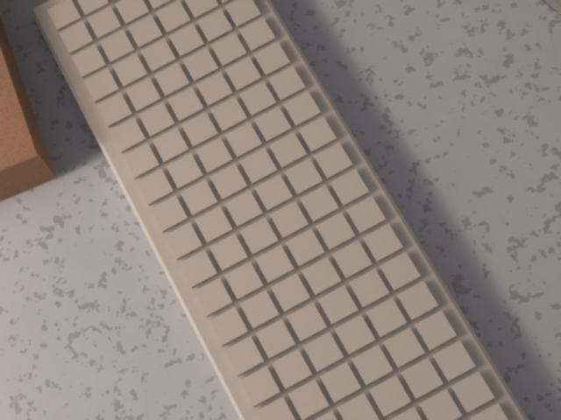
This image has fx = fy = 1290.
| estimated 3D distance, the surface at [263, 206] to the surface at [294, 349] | 0.085 metres |
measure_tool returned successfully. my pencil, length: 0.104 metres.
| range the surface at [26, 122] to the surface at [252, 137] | 0.13 metres |
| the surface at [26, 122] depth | 0.737 metres |
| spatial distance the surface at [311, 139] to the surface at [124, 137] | 0.109 metres |
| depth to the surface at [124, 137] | 0.744 metres |
